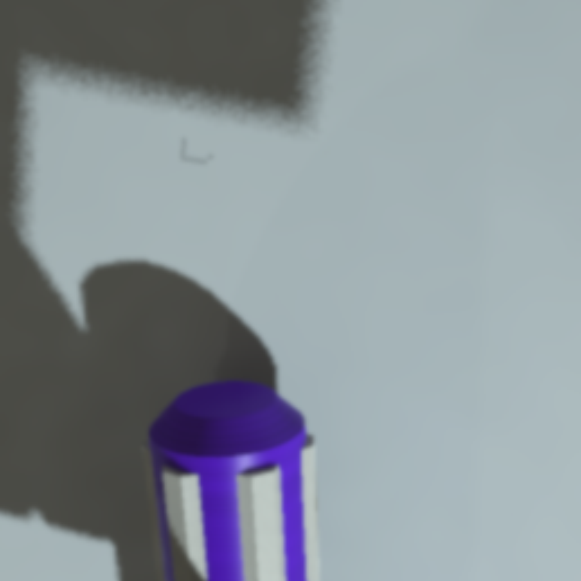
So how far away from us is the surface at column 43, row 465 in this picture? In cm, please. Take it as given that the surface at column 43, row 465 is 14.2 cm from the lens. 14.2 cm.
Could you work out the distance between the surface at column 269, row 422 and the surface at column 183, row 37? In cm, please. 4.8 cm.
